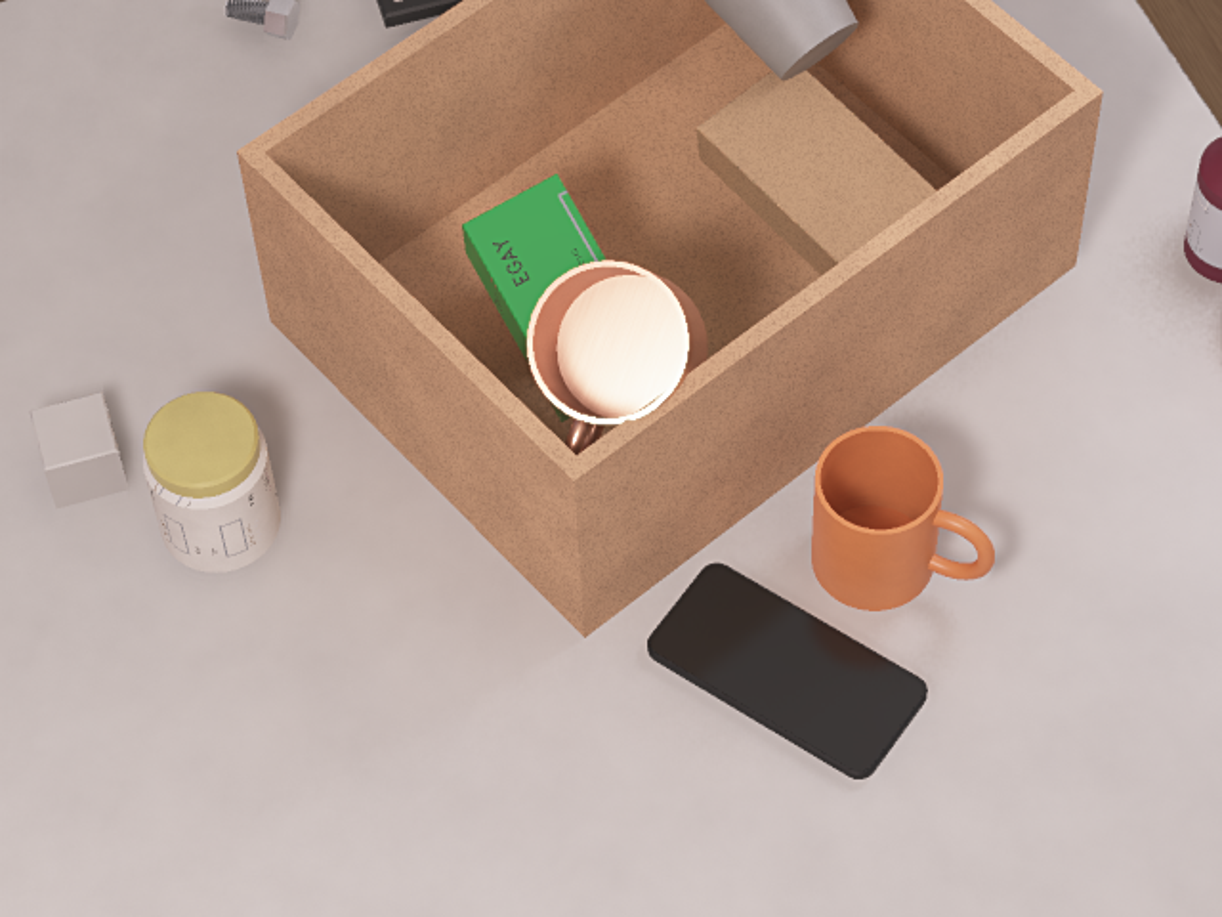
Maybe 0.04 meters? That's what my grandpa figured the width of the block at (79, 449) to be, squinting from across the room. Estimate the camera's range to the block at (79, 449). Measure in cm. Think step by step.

True span ~ 4.3 cm
Edges: (43, 459), (115, 440)
Apparent span = sqrt((115 - 43)**2 + (459 - 440)**2) = 74 px
Focal length ~ 3280 px
Distance from the camera = focal length * true span / apparent span = 3280 * 4.3 / 74 = 190.6 cm
